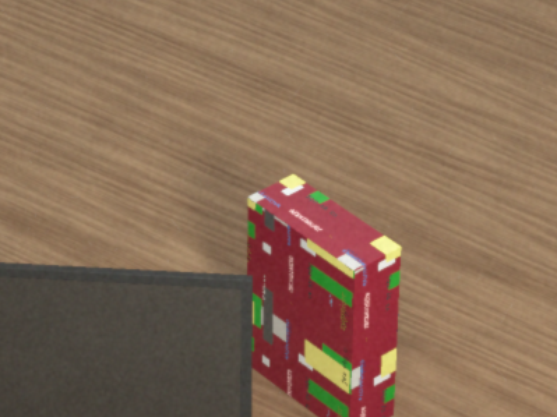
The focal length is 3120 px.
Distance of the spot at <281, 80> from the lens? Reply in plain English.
That's 3.56 metres.
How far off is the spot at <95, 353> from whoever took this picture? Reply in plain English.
Somewhere near 2.57 metres.
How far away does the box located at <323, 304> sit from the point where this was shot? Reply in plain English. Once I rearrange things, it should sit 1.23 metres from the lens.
Depth: 2.99 metres.
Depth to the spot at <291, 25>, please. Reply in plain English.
3.65 metres, roughly.
